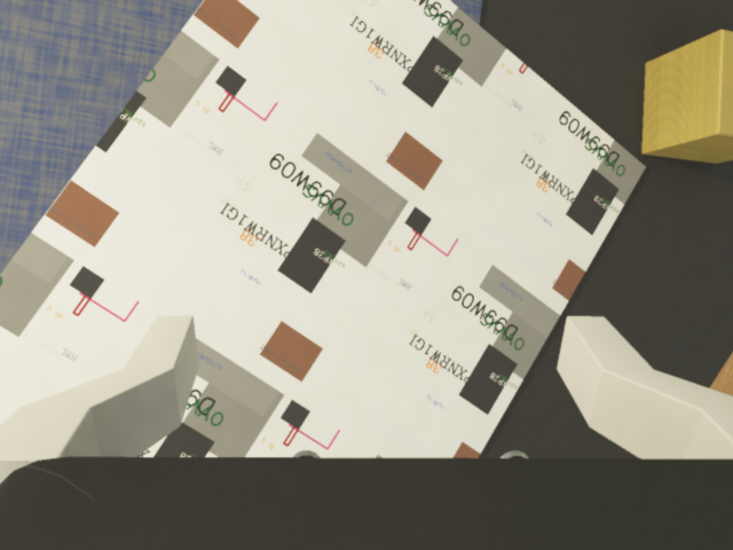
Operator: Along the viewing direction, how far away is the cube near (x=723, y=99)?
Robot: 28.5 centimeters
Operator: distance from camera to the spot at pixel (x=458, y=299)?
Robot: 29.2 centimeters
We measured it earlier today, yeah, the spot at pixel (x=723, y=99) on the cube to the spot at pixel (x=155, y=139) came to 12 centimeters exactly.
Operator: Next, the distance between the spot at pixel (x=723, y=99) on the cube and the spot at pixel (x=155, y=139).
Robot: 12 centimeters
